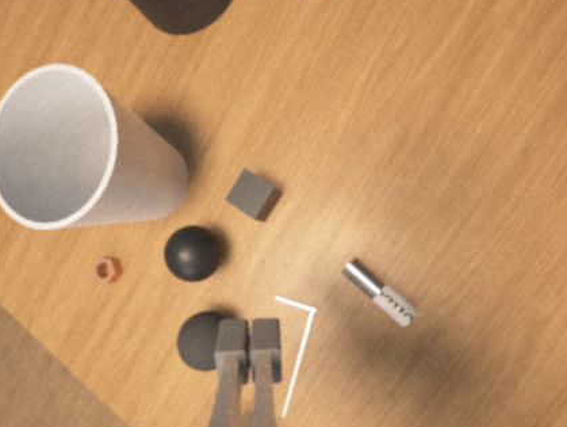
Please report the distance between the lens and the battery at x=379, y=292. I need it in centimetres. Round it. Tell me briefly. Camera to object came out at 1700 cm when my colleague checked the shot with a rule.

Roughly 20 cm. The 1700 cm figure must have the wrong number or unit.

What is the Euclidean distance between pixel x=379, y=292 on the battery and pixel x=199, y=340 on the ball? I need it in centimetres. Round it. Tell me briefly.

Estimated: 12 cm.

